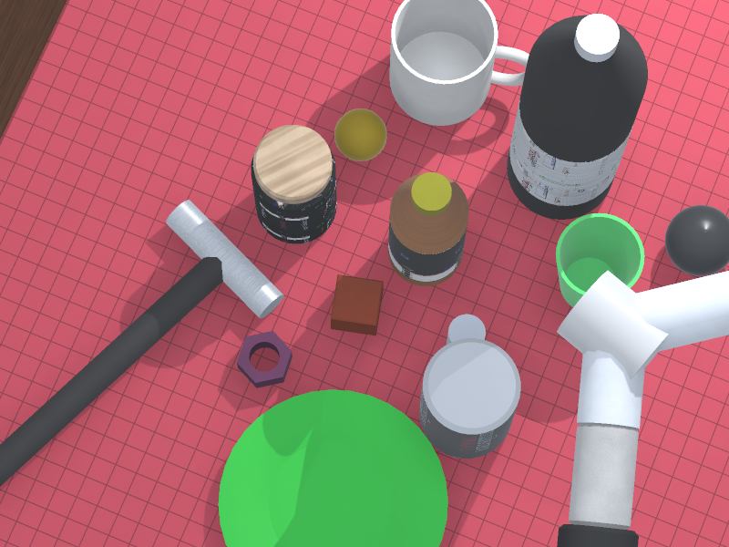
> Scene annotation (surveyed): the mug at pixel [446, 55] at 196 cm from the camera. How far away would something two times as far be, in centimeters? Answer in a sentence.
That would be 392 cm.
